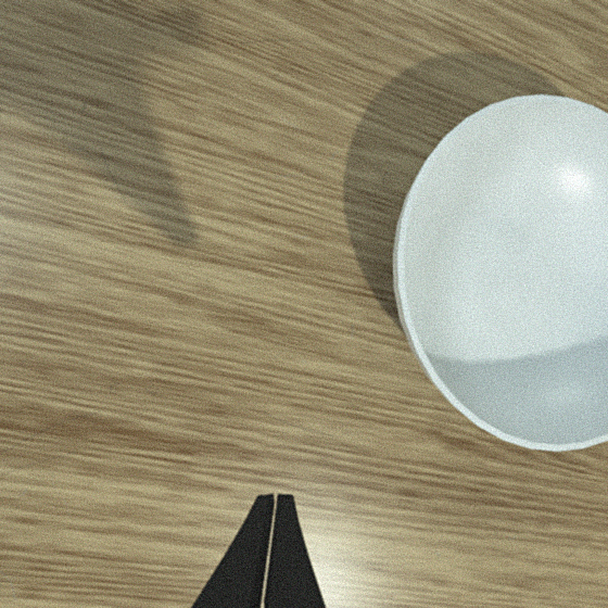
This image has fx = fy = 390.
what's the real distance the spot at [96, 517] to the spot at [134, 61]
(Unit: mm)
225 millimeters or so.
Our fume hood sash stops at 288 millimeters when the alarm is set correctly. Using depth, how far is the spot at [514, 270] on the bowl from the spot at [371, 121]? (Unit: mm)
Roughly 123 millimeters.
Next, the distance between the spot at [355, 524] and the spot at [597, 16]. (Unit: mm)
Roughly 358 millimeters.
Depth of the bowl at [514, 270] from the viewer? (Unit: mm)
The depth is 232 millimeters.
